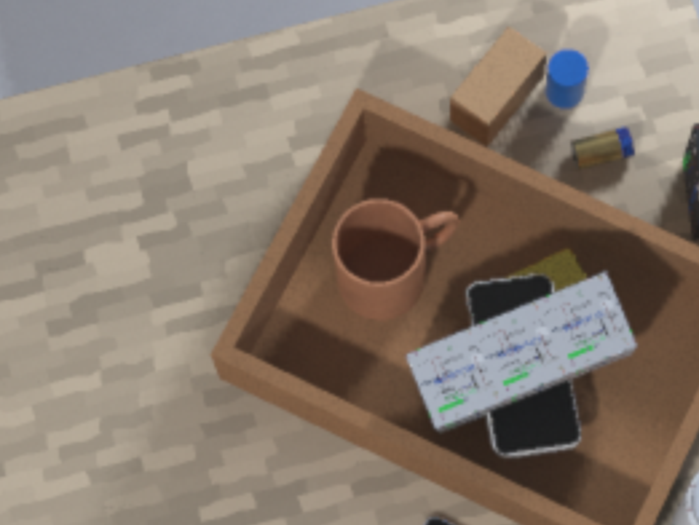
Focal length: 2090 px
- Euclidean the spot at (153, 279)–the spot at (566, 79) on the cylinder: 0.39 meters
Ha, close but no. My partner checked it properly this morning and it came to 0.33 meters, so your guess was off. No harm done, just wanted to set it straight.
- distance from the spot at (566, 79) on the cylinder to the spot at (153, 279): 0.33 meters
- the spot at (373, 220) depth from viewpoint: 1.47 meters
